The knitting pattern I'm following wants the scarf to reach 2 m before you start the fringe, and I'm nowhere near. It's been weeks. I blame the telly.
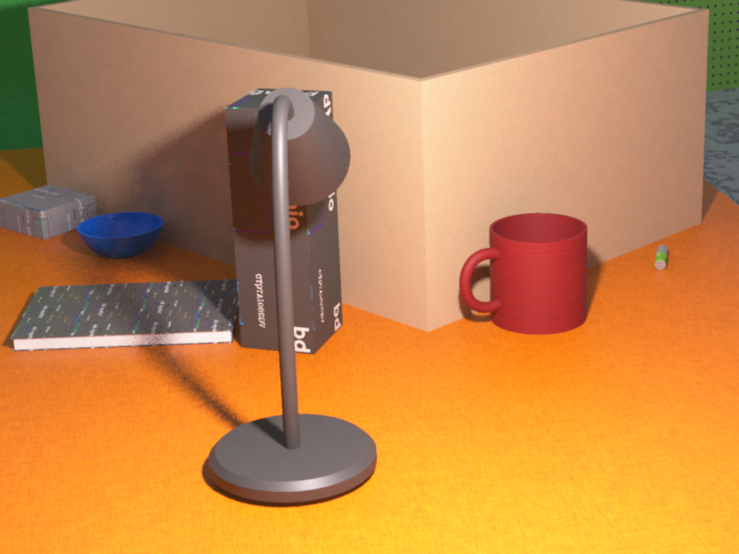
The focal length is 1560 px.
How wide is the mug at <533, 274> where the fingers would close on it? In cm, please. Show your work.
Depth ≈ 132.4 cm
Edges: (460, 273), (586, 273)
Span in the image = 586 - 460 = 126 px
True span = depth · span in the image / focal length = 132.4 · 126 / 1560 = 10.7 cm
